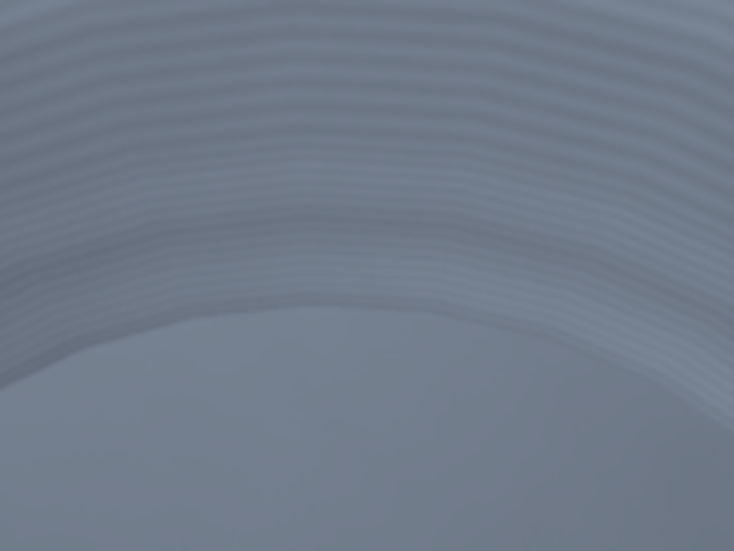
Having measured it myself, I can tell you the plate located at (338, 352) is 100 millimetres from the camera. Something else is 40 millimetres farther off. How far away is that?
140 millimetres.

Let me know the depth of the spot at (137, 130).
About 86 millimetres.

